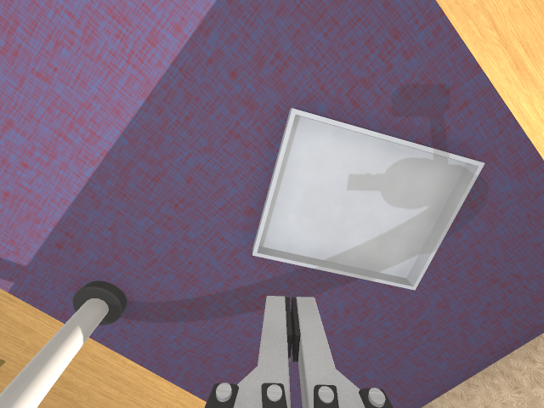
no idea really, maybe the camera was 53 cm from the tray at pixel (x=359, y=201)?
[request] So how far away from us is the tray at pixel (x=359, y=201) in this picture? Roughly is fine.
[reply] 43 cm
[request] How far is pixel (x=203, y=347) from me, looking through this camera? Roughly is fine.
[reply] 53 cm
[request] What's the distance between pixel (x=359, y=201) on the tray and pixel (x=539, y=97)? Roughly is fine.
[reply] 142 cm
